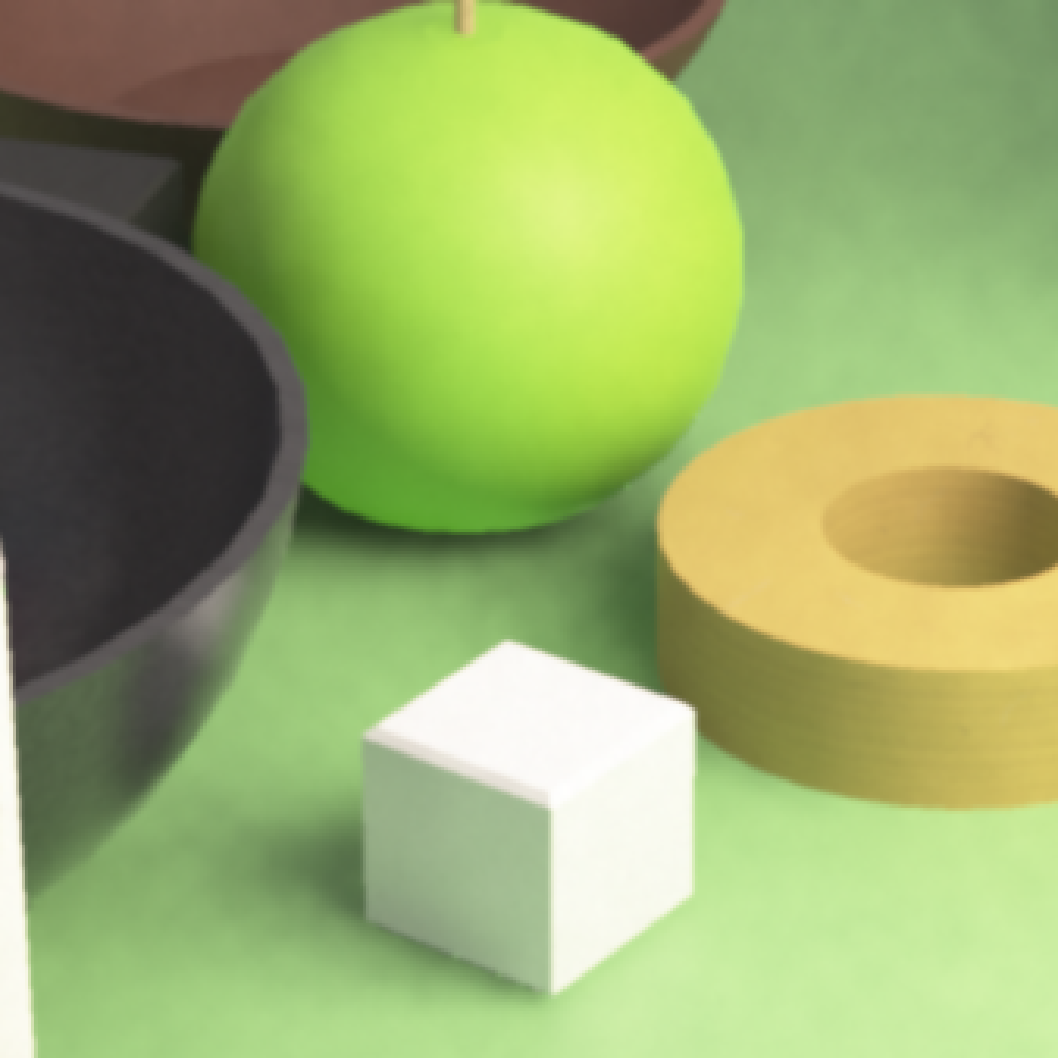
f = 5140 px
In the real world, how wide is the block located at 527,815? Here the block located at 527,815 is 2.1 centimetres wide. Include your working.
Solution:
Physical span = 2.1 cm (given)
No estimate is needed, so the answer is 2.1 cm.
